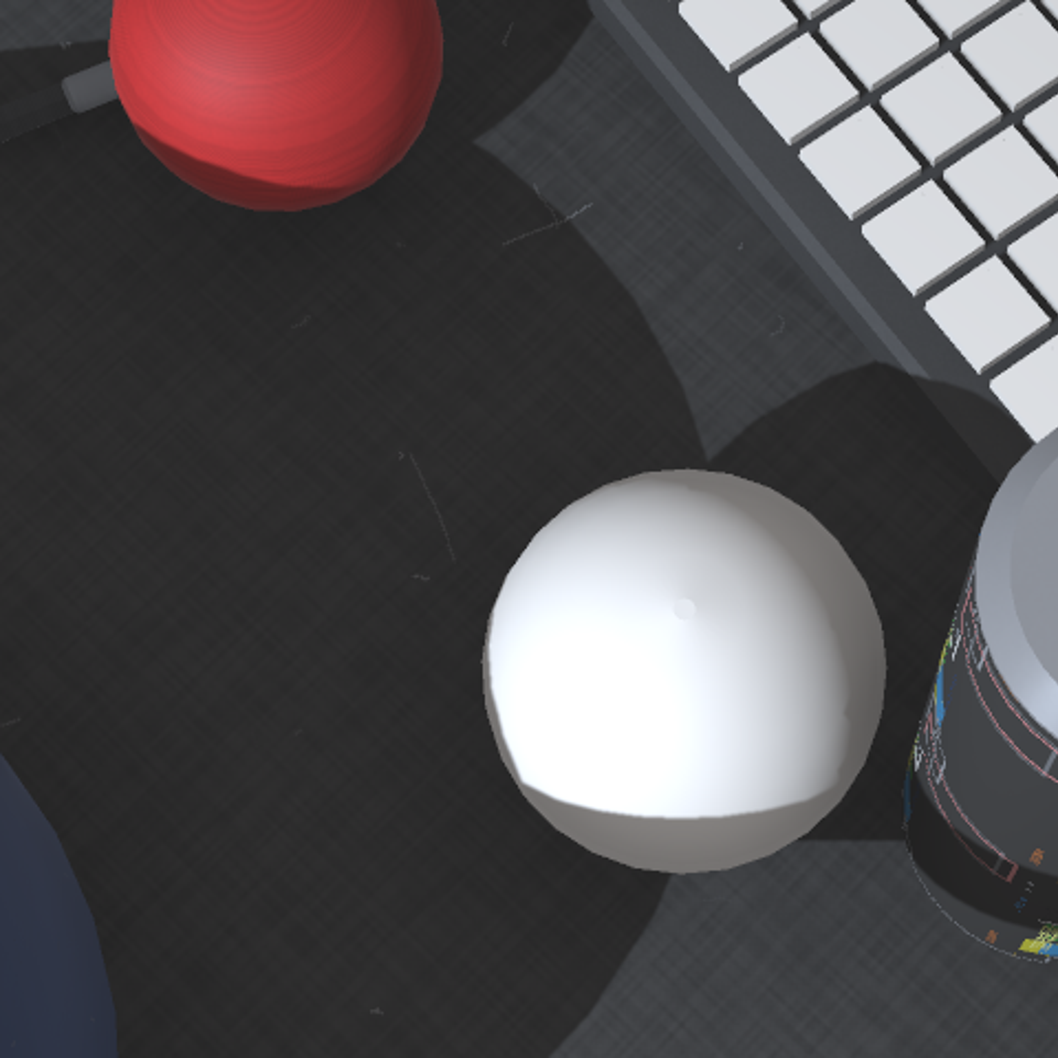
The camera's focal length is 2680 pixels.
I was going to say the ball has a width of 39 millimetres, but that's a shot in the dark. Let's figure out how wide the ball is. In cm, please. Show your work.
Depth ≈ 43.1 cm
Edges: (483, 671), (884, 671)
Span in pixels = 884 − 483 = 401 px
Physical span = depth × span in pixels ÷ focal length = 43.1 × 401 ÷ 2680 = 6.4 cm
